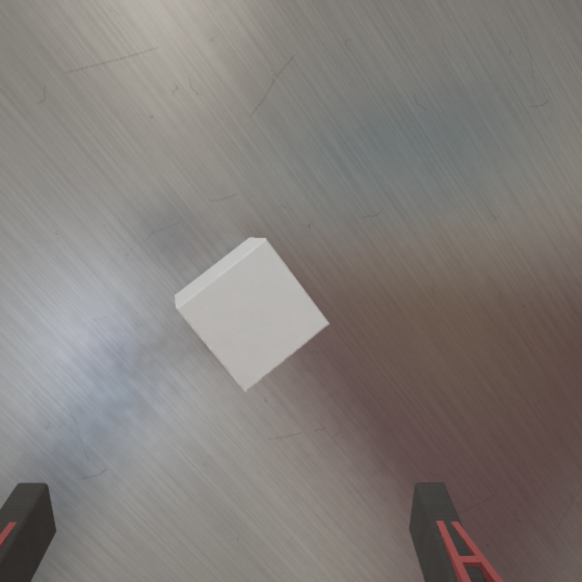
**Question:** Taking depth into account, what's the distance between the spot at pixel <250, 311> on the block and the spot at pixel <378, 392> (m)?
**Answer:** Roughly 0.102 metres

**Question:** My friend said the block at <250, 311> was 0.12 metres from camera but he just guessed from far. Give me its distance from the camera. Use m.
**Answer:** Roughly 0.205 metres

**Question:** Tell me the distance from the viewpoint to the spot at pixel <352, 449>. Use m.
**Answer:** Roughly 0.271 metres

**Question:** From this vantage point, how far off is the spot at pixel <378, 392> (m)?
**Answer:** Roughly 0.271 metres

